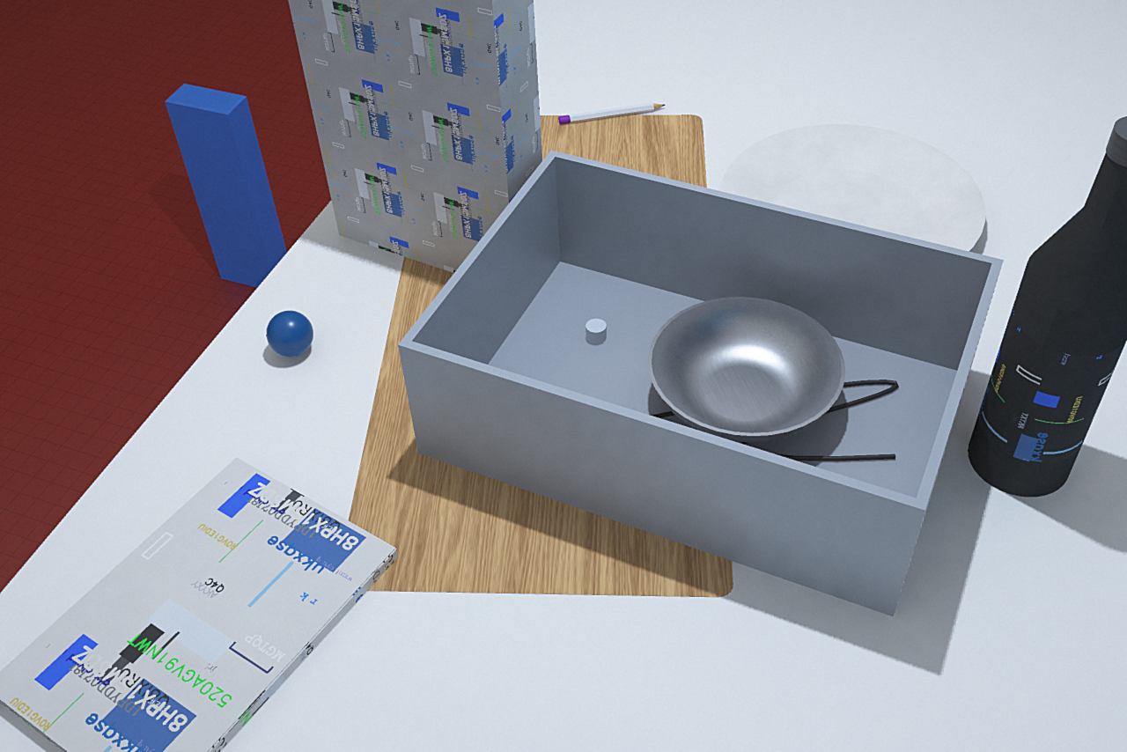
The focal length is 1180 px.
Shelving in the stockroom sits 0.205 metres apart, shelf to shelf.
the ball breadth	0.039 metres
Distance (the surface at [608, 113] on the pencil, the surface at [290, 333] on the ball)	0.451 metres
